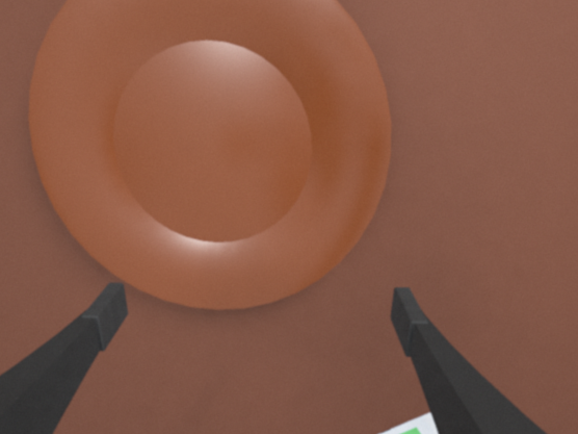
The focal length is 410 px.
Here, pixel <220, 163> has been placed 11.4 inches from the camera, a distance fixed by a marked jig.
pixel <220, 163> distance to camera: 11.4 inches
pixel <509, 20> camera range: 10.4 inches
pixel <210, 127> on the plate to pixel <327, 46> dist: 3.6 inches
